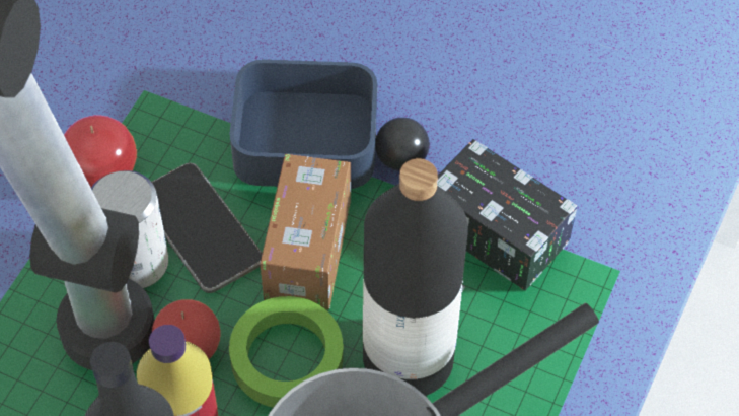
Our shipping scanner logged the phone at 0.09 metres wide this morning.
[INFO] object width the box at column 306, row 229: 0.09 metres
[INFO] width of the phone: 0.09 metres
